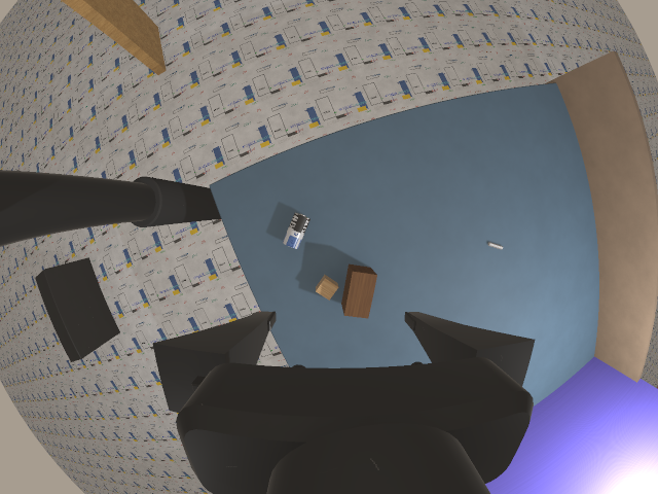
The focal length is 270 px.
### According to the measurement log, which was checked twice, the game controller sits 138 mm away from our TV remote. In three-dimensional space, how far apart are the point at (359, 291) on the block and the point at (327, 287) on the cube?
The direct distance between the point at (359, 291) on the block and the point at (327, 287) on the cube works out to 53 mm.

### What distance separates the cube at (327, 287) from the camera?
Along the camera's viewing axis, the cube at (327, 287) is 411 mm out.

